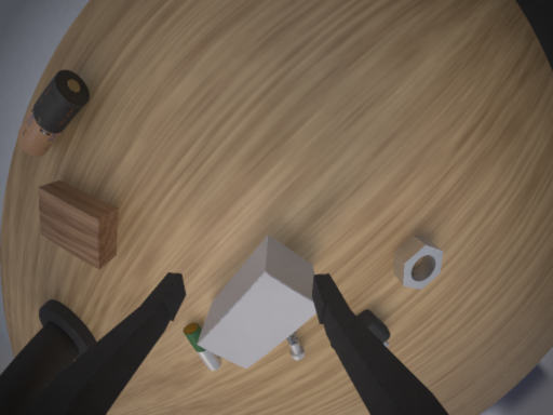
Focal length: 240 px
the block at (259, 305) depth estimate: 0.111 meters
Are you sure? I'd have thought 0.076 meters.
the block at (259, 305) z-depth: 0.111 meters
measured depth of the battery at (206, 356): 0.165 meters
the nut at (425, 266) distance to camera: 0.147 meters
